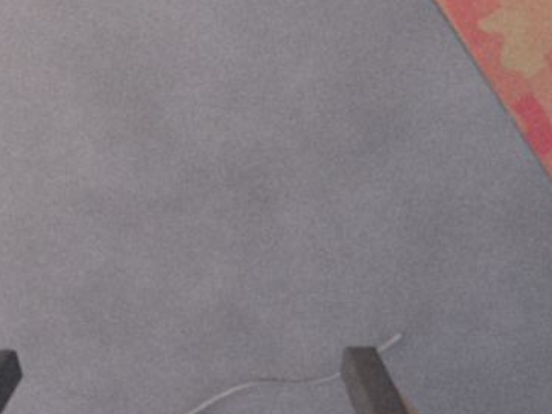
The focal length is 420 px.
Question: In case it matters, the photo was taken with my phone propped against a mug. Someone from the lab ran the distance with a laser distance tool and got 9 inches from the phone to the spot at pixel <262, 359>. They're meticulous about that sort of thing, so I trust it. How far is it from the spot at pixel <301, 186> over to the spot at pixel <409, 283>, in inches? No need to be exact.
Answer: 3 inches.

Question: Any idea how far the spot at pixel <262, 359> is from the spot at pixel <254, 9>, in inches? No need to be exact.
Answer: 7 inches.

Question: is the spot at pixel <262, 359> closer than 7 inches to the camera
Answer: No.

